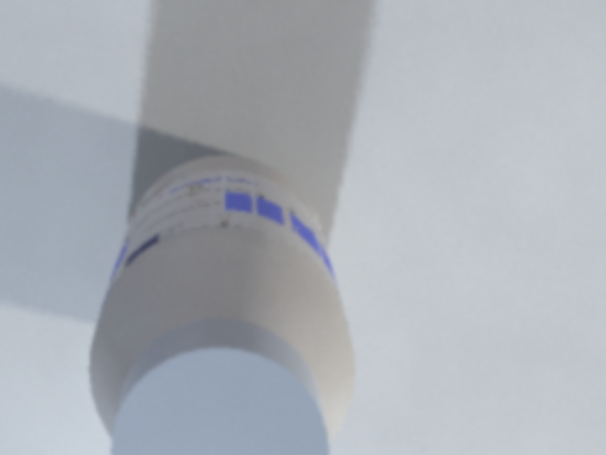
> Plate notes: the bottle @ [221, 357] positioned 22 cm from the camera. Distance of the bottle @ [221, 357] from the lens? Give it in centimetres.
22
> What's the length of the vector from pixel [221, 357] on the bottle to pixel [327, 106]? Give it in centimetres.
13.1
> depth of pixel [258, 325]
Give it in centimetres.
23.6
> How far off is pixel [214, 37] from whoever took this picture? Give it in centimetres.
33.3
